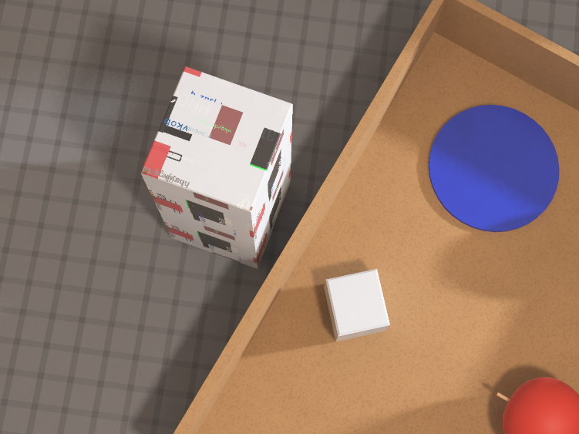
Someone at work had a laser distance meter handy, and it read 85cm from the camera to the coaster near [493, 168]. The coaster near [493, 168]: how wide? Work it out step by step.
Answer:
Distance: about 85.0 cm (your figure)
Edge pixels: (447, 122), (540, 214)
Apparent span = sqrt((540 - 447)^2 + (214 - 122)^2) = 131 px
Focal length: about 1080 px
Actual span = distance * apparent span / focal length = 85.0 * 131 / 1080 = 10.3 cm
